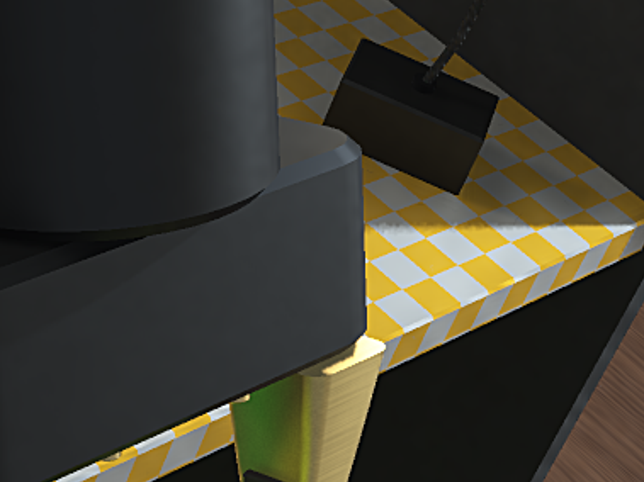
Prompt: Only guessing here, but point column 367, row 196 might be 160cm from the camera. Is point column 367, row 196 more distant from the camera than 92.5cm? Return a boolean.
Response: true

